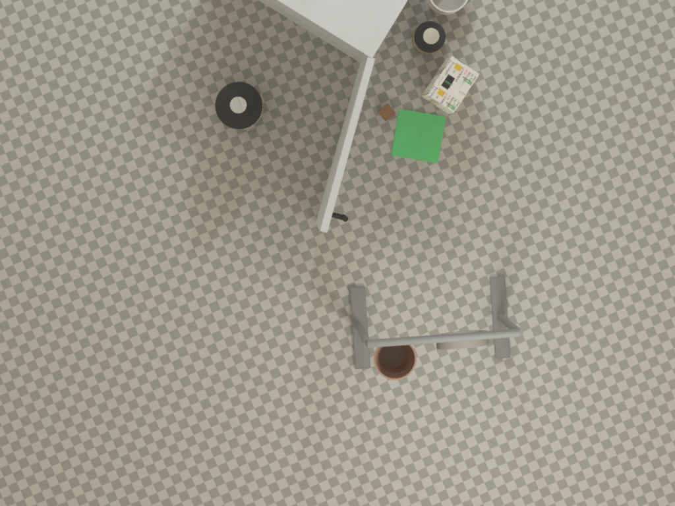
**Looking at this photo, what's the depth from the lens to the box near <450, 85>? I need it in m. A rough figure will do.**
4.9 metres

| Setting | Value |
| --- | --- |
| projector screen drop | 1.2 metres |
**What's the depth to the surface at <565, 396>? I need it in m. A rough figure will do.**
5.1 metres

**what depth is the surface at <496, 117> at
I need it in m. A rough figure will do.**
5.1 metres

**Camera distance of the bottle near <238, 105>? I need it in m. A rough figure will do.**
4.8 metres

